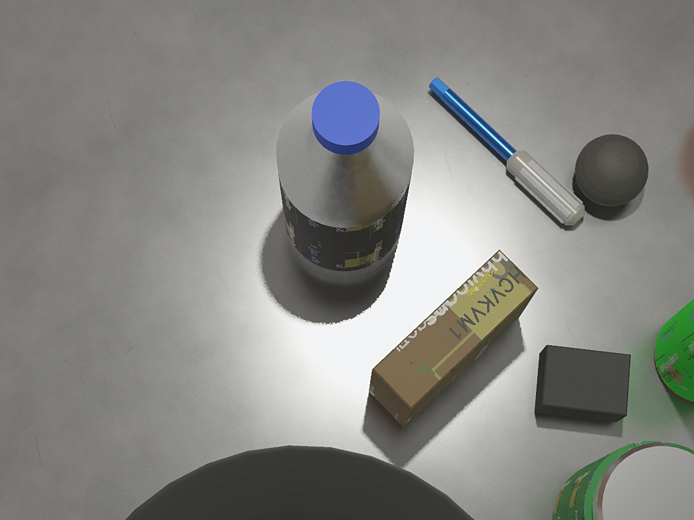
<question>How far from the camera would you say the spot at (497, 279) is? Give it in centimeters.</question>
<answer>67 cm, roughly.</answer>
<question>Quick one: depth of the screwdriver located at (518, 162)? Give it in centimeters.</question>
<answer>Close to 74.9 cm.</answer>
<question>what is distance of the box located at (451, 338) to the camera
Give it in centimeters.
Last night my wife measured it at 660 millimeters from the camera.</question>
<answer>I'll go with the given 66 cm.</answer>
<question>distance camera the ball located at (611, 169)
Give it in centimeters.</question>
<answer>That's 72 cm.</answer>
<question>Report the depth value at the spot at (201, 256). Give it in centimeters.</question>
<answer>That's 74.6 cm.</answer>
